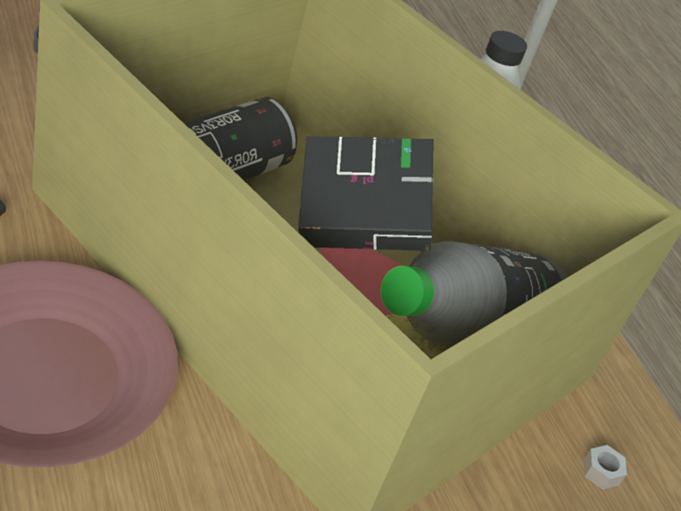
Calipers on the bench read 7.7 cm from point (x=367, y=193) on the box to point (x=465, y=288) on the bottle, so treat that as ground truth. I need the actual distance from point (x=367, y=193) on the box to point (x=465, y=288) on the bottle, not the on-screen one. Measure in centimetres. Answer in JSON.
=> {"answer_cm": 7.7}
